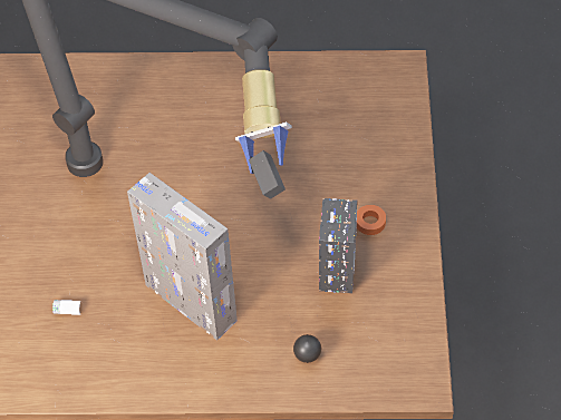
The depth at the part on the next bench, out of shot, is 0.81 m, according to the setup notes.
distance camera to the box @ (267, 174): 2.24 m.
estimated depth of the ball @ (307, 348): 2.37 m.
